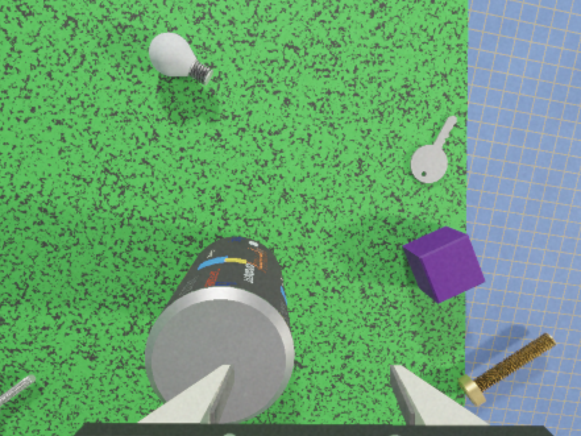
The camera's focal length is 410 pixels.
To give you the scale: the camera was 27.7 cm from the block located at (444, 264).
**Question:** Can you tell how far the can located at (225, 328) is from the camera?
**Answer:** 18.3 cm.

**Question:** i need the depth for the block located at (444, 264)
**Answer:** According to the information above, 27.7 cm.

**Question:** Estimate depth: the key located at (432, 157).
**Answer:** 30 cm from the camera.

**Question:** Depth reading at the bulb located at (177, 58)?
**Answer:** Depth: 25.9 cm.

